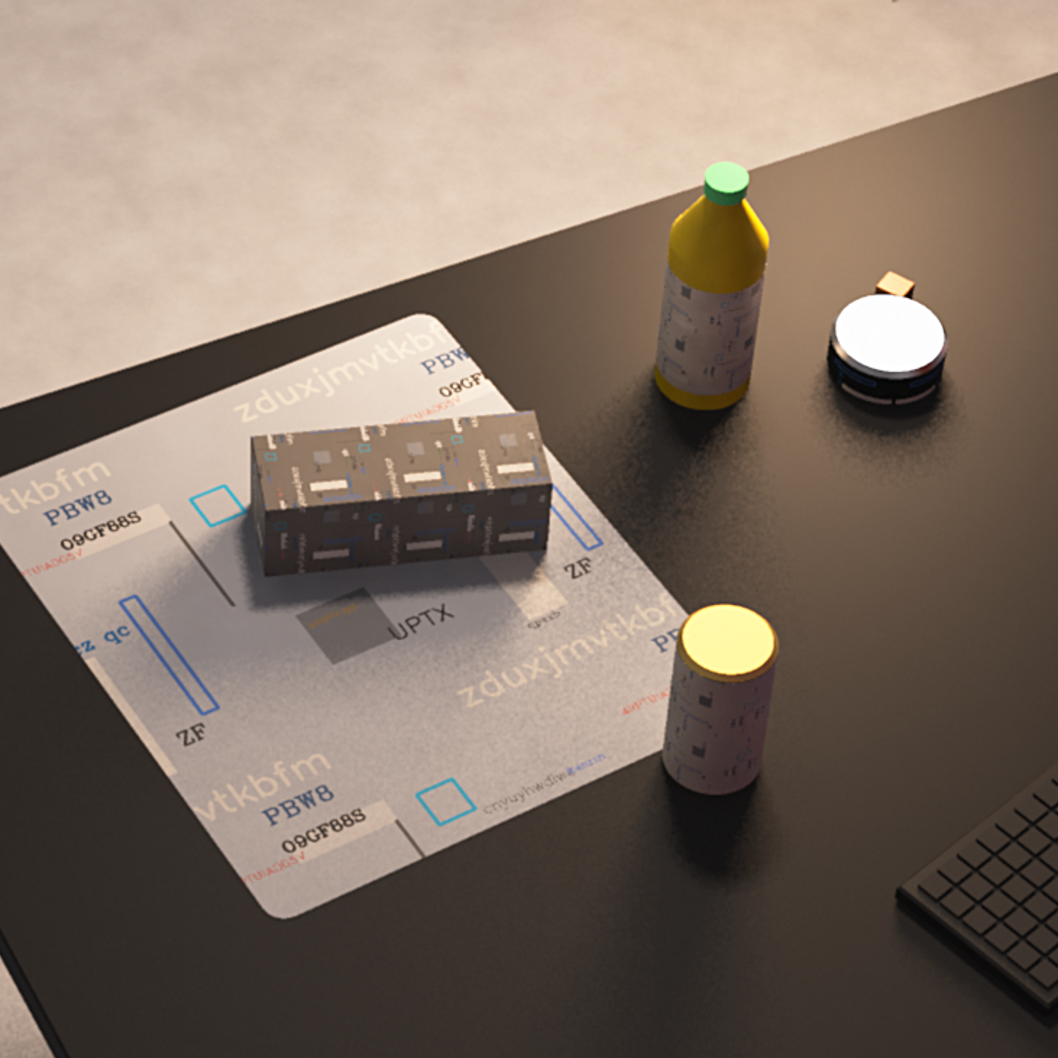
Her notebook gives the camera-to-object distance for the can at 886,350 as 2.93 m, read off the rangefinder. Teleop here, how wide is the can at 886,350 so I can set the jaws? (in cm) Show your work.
Distance: about 293.0 cm, as given
Edges: (830, 340), (944, 359)
Size in pixels = sqrt((944 - 830)^2 + (359 - 340)^2) = 116 px
Focal length: about 4070 px
Real size = distance * size in pixels / focal length = 293.0 * 116 / 4070 = 8.4 cm
